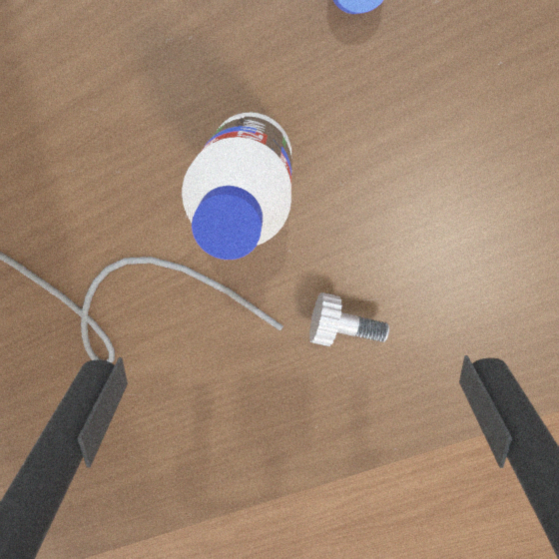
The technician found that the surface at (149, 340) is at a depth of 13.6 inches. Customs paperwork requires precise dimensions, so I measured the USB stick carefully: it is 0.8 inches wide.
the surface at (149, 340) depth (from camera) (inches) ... 13.6
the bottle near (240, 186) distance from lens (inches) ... 7.3
